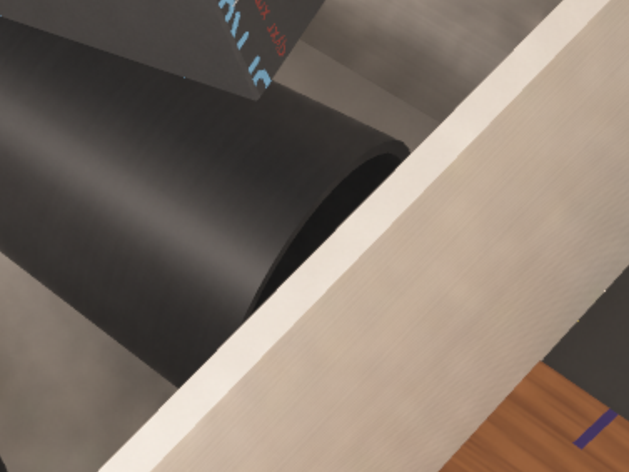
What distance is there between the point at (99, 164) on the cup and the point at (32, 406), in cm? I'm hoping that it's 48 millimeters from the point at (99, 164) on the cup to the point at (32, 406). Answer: 5.9
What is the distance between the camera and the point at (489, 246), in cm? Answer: 91.6
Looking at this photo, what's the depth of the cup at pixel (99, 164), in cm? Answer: 93.7
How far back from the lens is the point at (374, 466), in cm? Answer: 92.8
